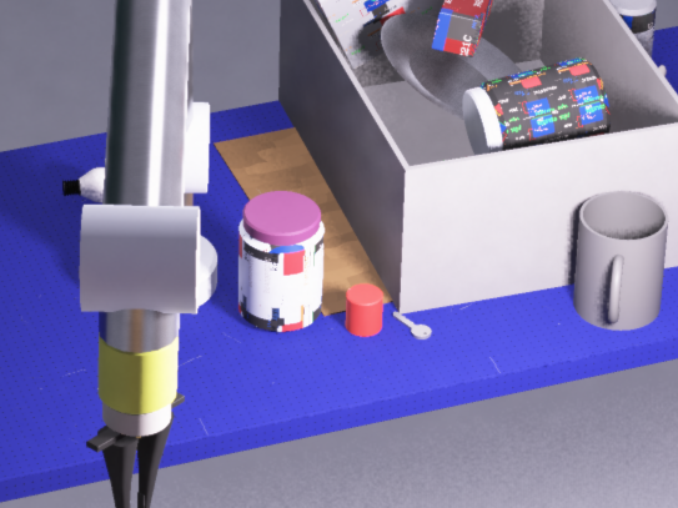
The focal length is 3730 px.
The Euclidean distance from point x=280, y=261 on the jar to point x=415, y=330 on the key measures 0.16 m.
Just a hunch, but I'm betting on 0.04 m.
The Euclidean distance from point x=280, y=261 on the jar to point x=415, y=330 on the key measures 0.16 m.
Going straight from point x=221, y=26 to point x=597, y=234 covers 2.24 m.
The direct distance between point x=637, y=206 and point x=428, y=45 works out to 0.3 m.
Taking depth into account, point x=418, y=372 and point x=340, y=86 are 0.33 m apart.
